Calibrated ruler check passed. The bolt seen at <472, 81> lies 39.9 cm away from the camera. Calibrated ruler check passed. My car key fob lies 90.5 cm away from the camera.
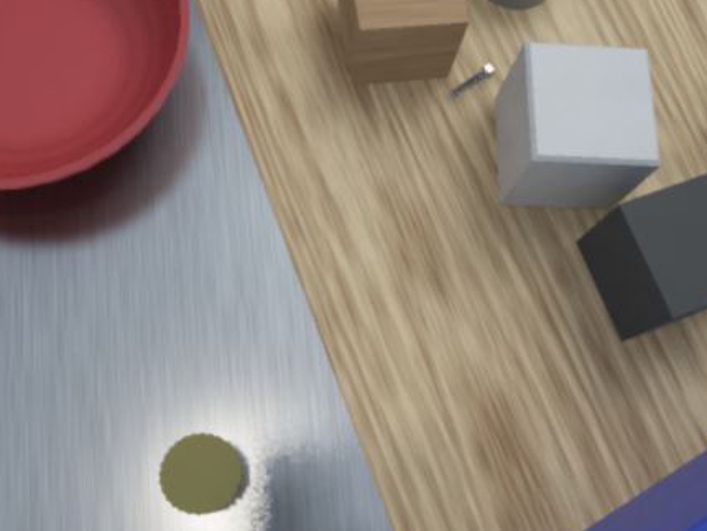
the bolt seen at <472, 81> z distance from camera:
39.9 cm.
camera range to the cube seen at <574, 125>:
33.8 cm.
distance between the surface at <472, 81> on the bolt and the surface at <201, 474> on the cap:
22.9 cm.
